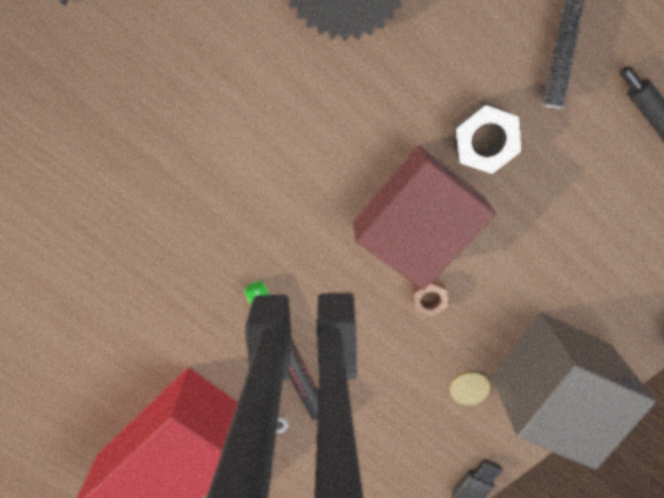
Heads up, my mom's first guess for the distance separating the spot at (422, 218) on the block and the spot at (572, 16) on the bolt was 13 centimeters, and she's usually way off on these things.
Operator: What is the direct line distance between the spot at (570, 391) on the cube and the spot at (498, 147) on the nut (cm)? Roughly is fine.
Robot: 12 centimeters
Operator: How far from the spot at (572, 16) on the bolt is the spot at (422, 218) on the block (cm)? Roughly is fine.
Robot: 10 centimeters
